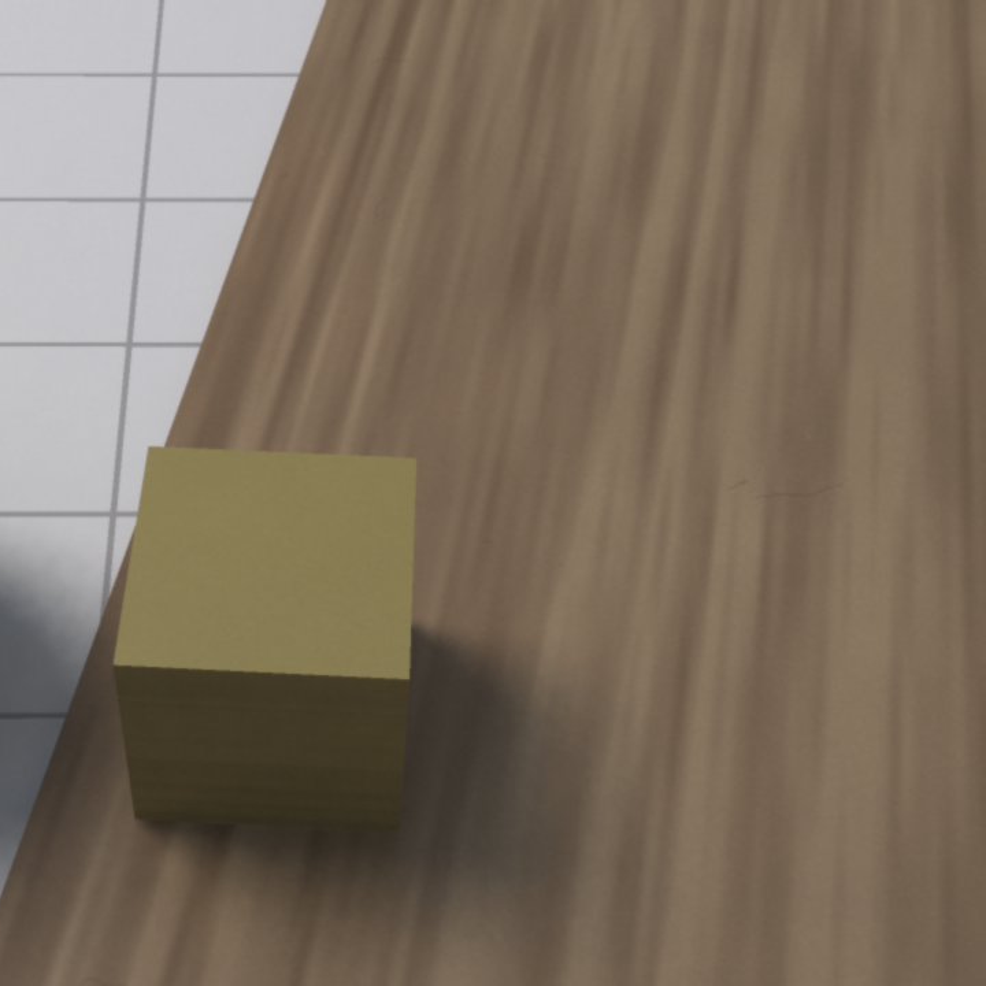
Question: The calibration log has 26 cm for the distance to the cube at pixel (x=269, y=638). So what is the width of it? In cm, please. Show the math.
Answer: Distance from the camera ≈ 26.0 cm, as given
Opposite edges: (118, 632), (409, 645)
Apparent span = √((409 − 118)² + (645 − 632)²) = 291 px
Focal length ≈ 1840 px
Real span = distance from the camera × apparent span ÷ focal length = 26.0 × 291 ÷ 1840 = 4.1 cm
